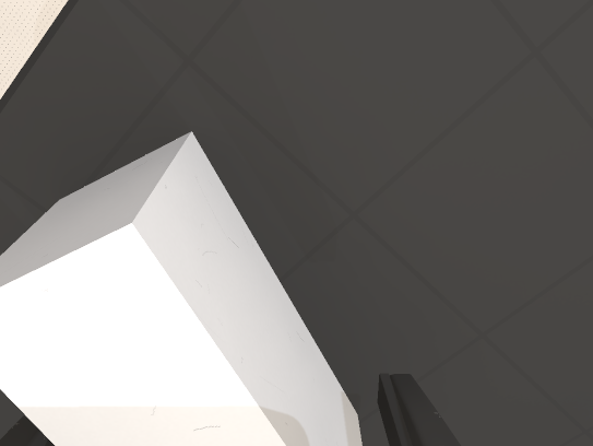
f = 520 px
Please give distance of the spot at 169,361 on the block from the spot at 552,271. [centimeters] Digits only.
9.4
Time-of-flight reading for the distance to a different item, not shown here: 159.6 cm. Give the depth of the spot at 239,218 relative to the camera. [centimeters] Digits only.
11.6
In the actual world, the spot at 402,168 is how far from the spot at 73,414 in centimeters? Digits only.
8
